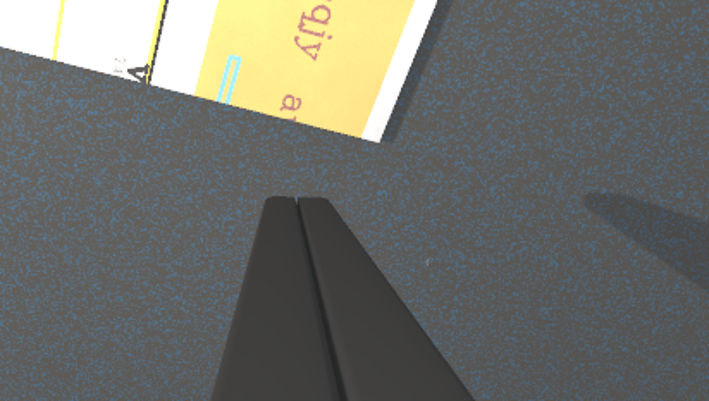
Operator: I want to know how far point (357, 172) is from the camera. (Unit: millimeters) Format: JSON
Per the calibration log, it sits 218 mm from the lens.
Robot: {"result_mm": 218}
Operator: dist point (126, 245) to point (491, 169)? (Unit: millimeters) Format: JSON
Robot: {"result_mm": 132}
